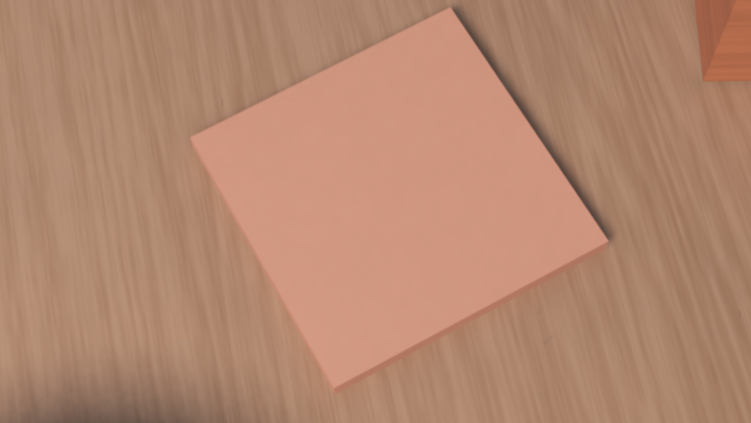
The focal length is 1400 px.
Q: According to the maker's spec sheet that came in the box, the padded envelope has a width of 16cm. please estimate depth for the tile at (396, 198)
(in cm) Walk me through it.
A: Actual span ≈ 8.4 cm
Edges: (262, 266), (528, 123)
Span in pixels = √((528 - 262)² + (266 - 123)²) = 302 px
Distance = focal length · actual span / span in pixels = 1400 · 8.4 / 302 = 38.9 cm
